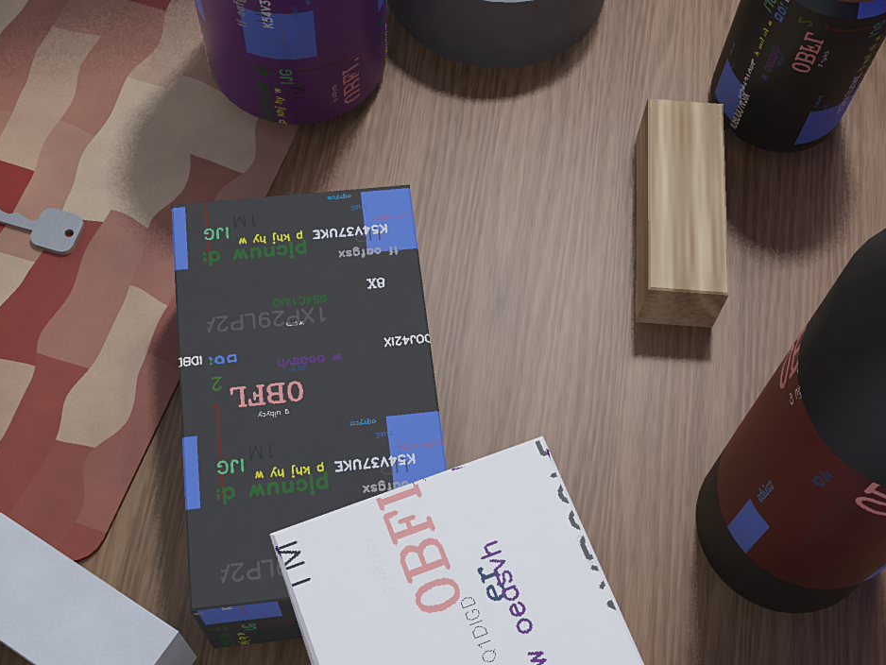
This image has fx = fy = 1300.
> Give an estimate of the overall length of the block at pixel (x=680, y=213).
10.2 cm
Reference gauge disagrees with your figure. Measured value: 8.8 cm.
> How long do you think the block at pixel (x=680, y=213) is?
8.8 cm
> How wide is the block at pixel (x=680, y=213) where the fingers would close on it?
3.3 cm
